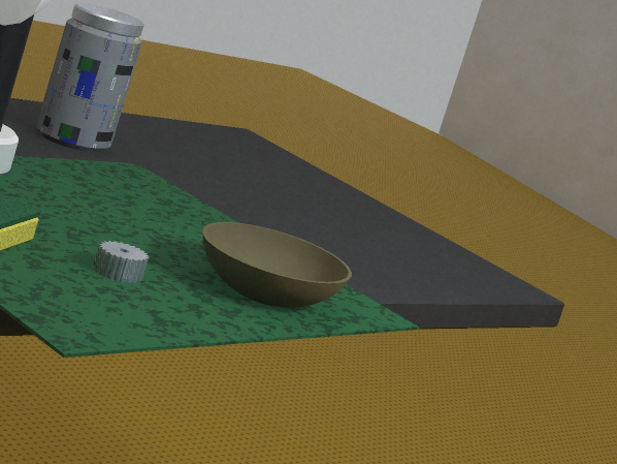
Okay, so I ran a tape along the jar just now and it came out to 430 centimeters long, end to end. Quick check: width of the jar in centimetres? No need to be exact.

About 8 centimeters.

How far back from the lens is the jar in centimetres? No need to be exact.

Around 132 centimeters.

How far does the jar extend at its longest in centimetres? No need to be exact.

It looks closer to 14 centimeters, so I'd double-check that 430 centimeters.

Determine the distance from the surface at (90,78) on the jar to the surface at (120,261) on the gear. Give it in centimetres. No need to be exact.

It comes to 38 centimeters.

